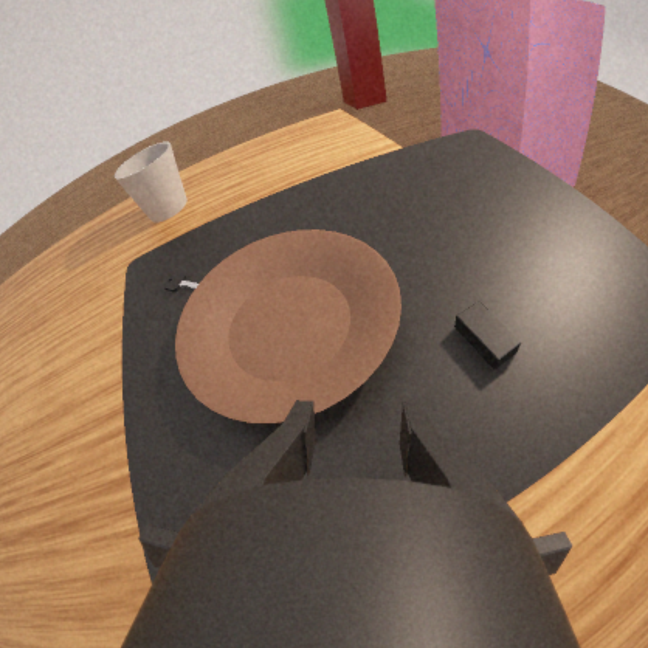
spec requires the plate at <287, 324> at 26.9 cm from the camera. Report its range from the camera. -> about 25.6 cm
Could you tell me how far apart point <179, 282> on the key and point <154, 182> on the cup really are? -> about 14 cm
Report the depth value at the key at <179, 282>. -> about 31.2 cm
